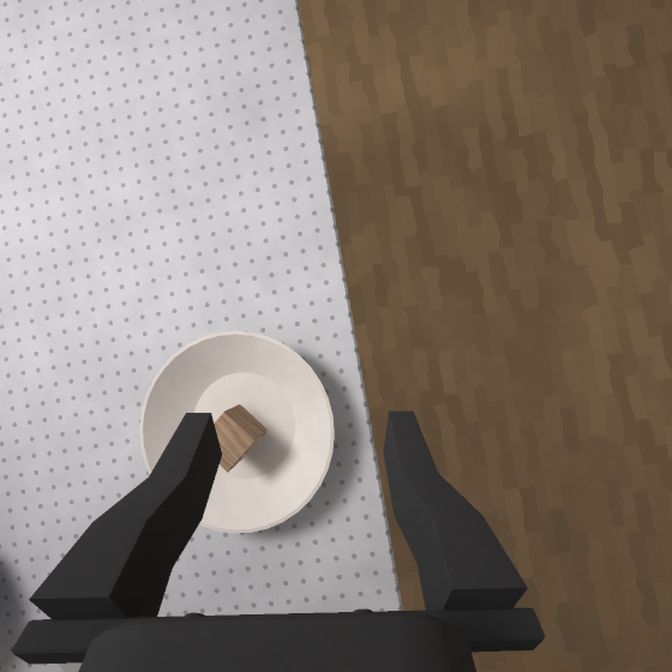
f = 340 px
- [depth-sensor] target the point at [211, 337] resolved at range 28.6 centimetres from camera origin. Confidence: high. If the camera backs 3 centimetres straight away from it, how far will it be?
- 31.6 centimetres
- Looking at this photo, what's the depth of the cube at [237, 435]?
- approx. 26.8 centimetres
